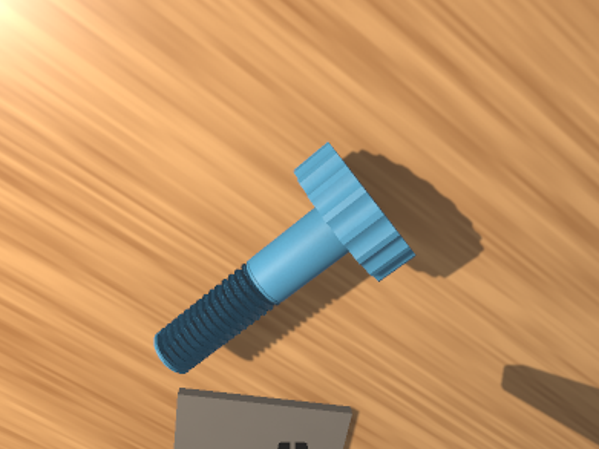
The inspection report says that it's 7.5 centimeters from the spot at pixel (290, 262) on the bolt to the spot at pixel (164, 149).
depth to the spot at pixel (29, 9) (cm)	18.3
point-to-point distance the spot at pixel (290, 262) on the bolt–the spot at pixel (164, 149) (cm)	7.5
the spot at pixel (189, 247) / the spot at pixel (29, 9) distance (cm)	11.1
